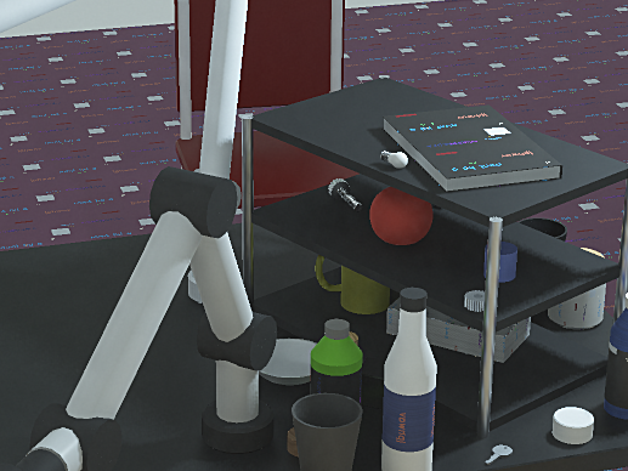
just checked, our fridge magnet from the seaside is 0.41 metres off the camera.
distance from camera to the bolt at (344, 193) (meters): 2.36
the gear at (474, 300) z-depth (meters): 2.08
